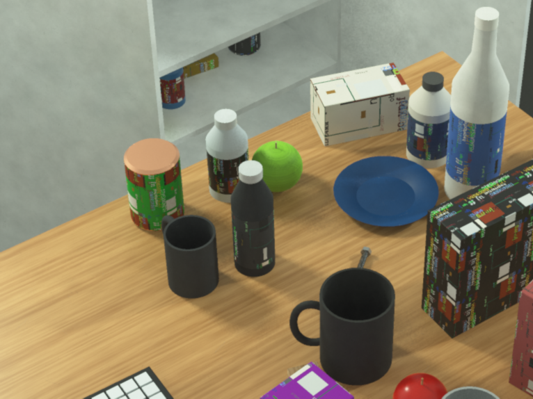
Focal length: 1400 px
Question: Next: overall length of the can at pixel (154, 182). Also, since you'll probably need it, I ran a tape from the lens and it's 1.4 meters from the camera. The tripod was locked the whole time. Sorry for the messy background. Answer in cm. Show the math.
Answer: Depth ≈ 140.0 cm (given)
Opposite edges: (150, 138), (158, 230)
Span in pixels = √((158 - 150)² + (230 - 138)²) = 92 px
Physical span = depth × span in pixels / focal length = 140.0 × 92 / 1400 = 9.2 cm
